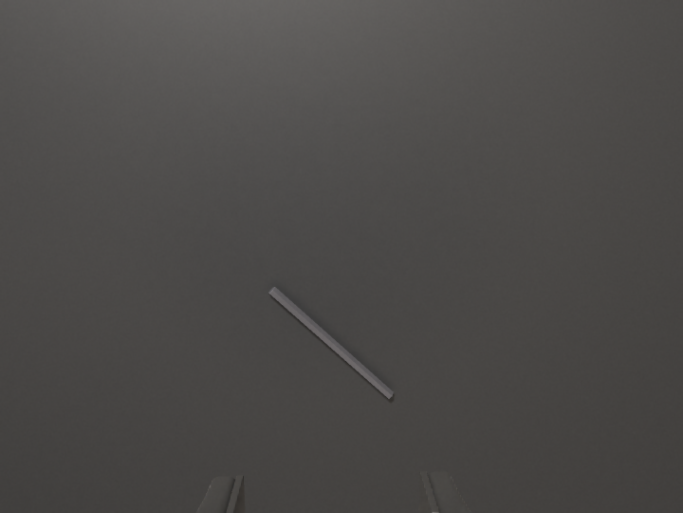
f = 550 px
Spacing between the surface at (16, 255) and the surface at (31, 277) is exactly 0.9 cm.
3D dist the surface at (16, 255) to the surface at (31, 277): 0.9 cm
